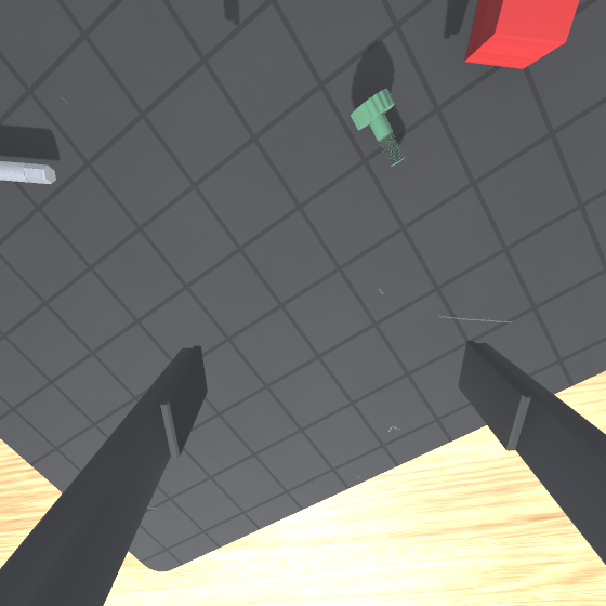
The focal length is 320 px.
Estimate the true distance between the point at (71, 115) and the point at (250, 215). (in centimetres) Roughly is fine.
10
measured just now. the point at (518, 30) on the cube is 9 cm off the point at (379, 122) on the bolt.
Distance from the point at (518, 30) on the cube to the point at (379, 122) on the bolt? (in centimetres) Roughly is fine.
9
